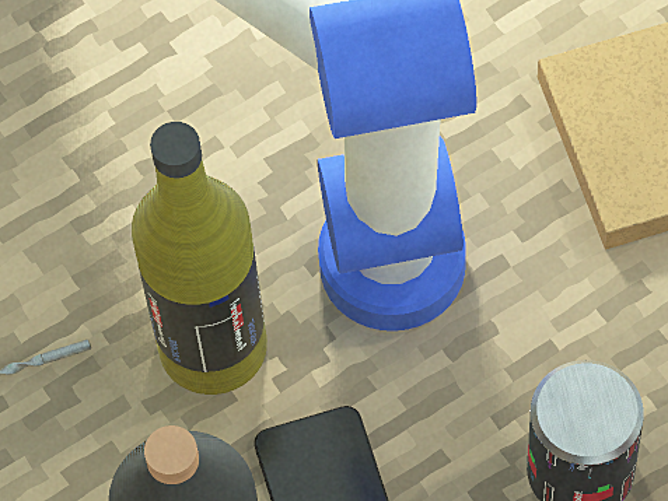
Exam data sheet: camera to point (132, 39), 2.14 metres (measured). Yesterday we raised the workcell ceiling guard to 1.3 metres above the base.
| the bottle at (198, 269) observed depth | 1.84 metres |
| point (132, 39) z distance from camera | 2.14 metres |
